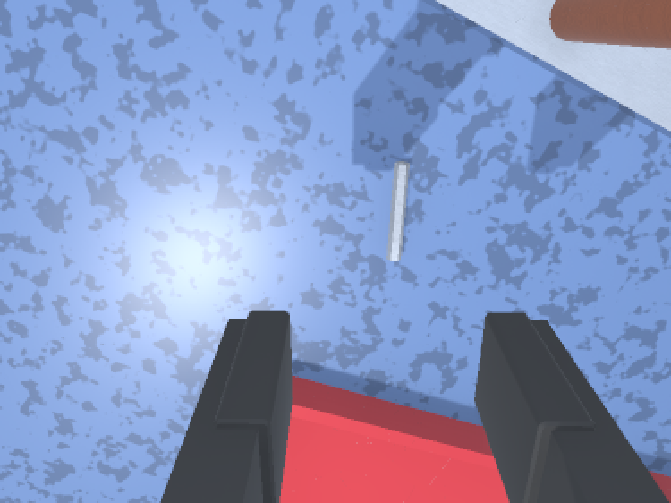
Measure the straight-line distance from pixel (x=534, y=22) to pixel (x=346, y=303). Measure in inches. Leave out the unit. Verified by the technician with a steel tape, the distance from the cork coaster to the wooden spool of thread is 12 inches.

37.4

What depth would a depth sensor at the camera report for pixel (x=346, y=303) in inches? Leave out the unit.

7.6

